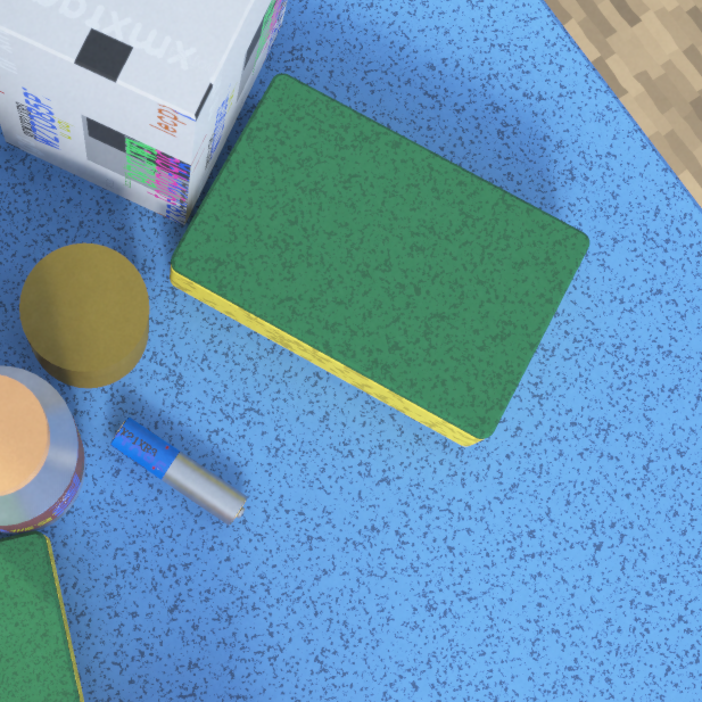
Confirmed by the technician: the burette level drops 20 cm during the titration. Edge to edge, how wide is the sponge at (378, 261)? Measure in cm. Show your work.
Distance: about 52.7 cm
Edge pixels: (320, 367), (435, 152)
Span in the image = sqrt((435 - 320)^2 + (367 - 152)^2) = 244 px
Focal length: about 1740 px
Physical span = distance * span in the image / focal length = 52.7 * 244 / 1740 = 7.4 cm
